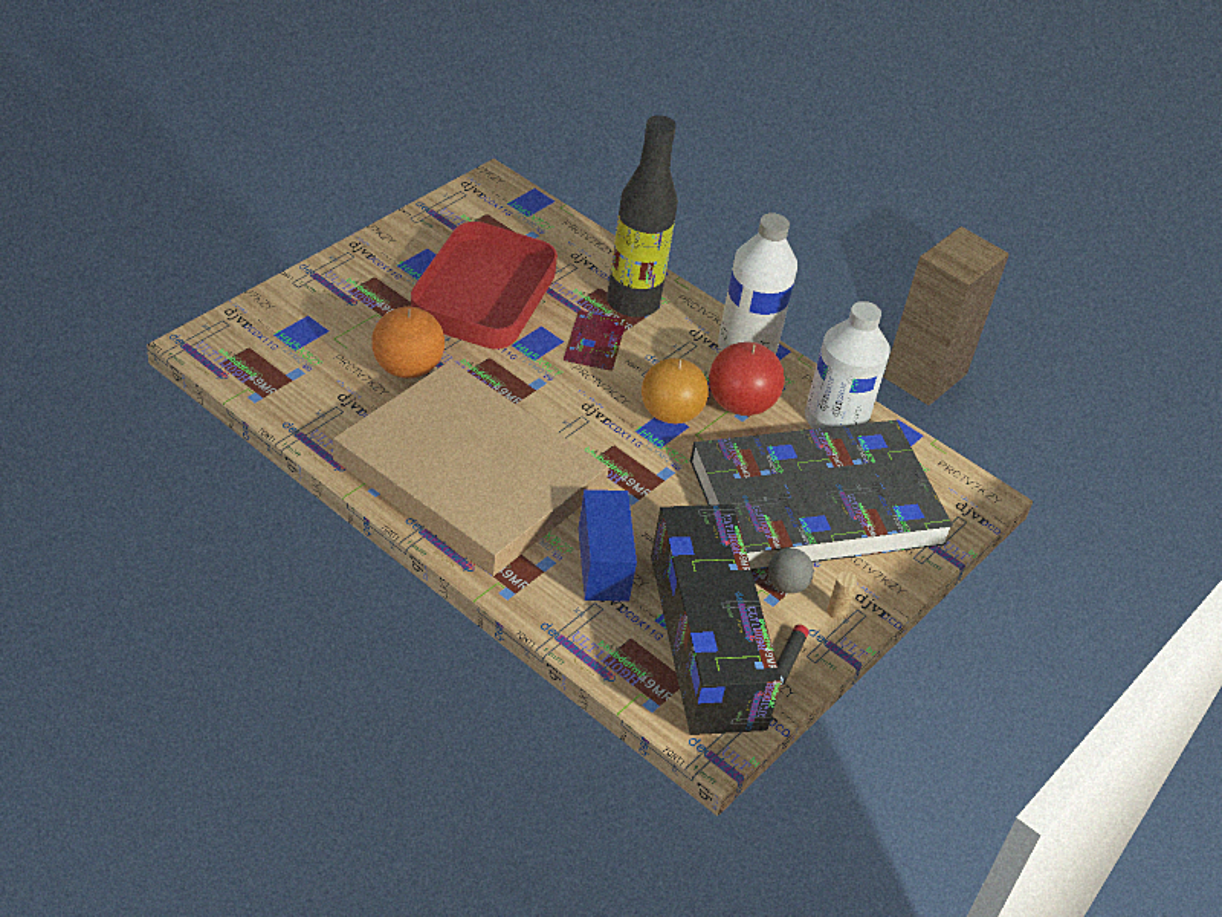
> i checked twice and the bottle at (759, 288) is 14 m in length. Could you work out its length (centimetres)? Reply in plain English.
About 14 centimetres, going by the photo. Is 14 m a typo?
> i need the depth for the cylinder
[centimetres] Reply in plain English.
The cylinder sits about 156 centimetres away.
